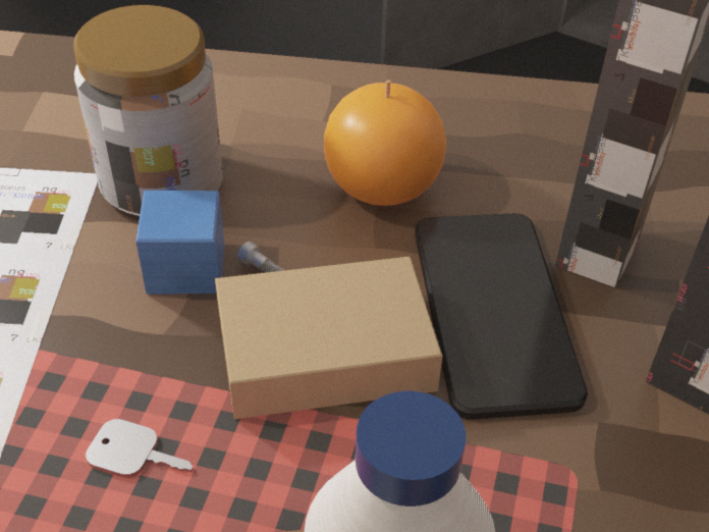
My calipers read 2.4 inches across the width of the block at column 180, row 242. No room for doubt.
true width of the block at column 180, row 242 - 2.4 inches
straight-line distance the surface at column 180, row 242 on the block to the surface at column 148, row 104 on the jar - 3.9 inches
